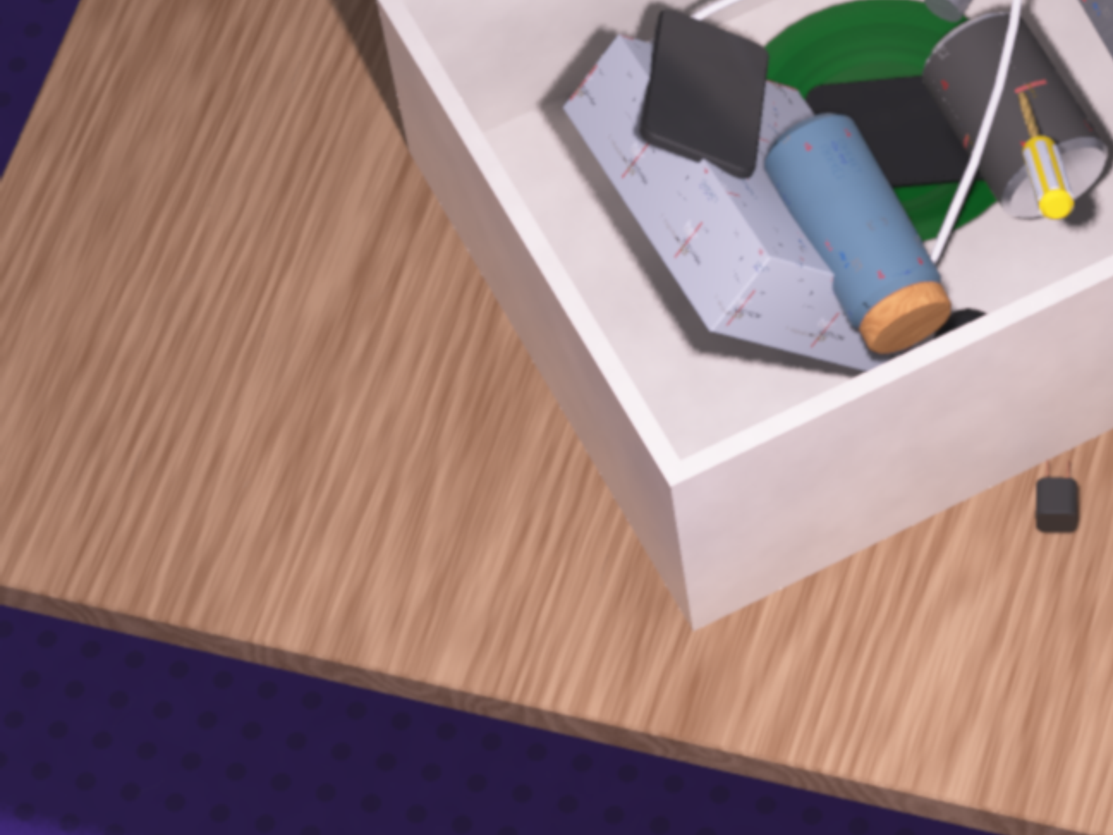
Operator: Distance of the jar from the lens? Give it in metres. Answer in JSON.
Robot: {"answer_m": 2.98}
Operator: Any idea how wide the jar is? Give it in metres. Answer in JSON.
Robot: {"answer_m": 0.06}
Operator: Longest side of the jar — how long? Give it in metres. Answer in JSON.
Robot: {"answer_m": 0.15}
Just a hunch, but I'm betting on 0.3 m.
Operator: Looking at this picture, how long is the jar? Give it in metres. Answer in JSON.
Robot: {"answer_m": 0.15}
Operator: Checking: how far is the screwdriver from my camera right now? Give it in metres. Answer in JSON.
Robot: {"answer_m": 3.01}
